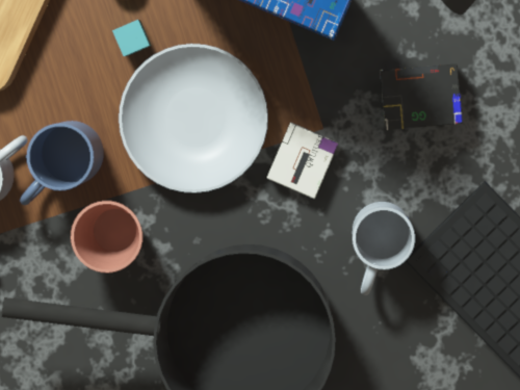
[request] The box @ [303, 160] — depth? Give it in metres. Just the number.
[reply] 2.43
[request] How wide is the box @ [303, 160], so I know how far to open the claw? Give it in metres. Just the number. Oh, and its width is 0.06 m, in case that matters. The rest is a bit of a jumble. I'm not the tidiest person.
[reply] 0.06
